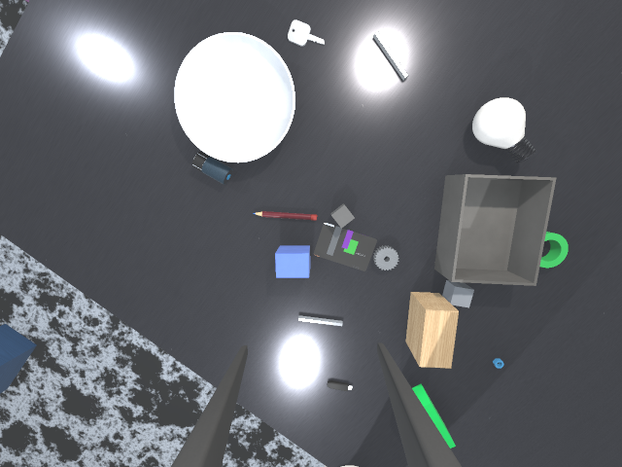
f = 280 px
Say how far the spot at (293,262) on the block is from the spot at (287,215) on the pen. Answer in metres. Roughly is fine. 0.07
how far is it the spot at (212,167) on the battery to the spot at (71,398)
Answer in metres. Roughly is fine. 1.85
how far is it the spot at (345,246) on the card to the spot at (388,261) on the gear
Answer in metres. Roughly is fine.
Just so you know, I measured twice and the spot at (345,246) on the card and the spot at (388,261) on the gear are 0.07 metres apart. 0.07
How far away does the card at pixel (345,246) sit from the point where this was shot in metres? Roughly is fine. 0.45
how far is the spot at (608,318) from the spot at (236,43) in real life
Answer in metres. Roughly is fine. 0.71
